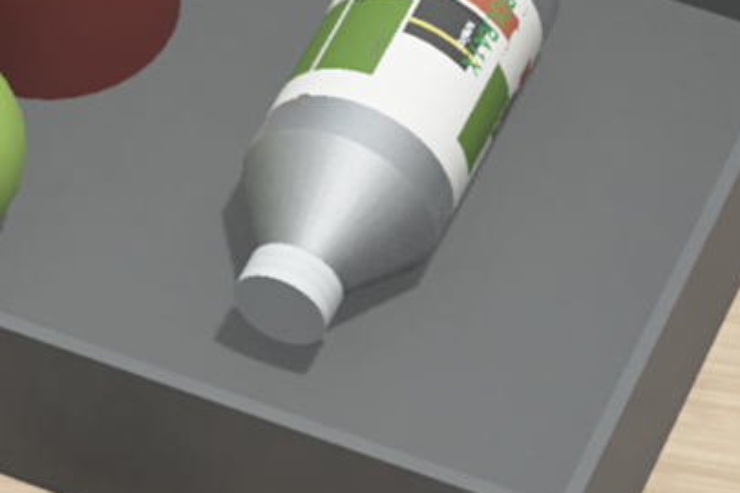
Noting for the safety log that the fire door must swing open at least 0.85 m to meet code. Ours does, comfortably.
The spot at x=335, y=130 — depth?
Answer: about 1.33 m
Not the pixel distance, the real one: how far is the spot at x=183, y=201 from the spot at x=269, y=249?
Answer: about 0.08 m
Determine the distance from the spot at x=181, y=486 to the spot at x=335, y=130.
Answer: about 0.12 m
